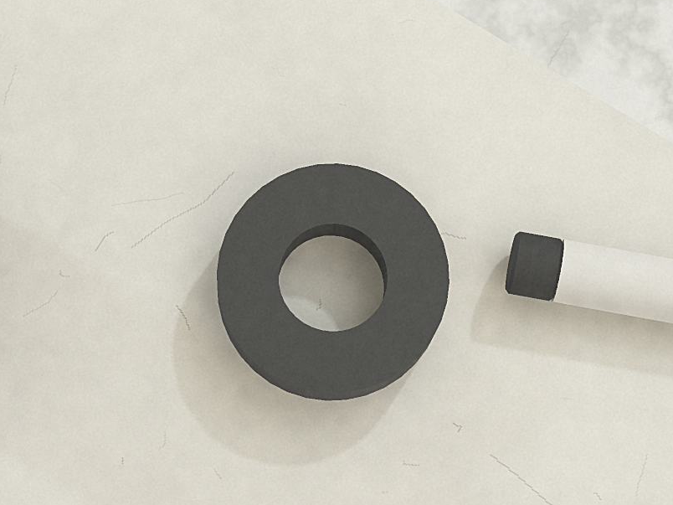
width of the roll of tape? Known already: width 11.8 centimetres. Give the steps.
Physical span = 11.8 cm (given)
So the width is 11.8 cm.
